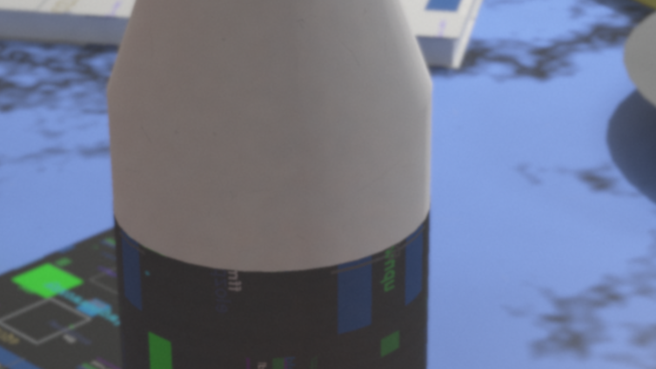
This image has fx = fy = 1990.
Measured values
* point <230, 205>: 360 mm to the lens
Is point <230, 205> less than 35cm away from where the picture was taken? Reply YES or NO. NO.
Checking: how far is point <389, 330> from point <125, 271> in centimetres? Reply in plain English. I get 5.2cm.
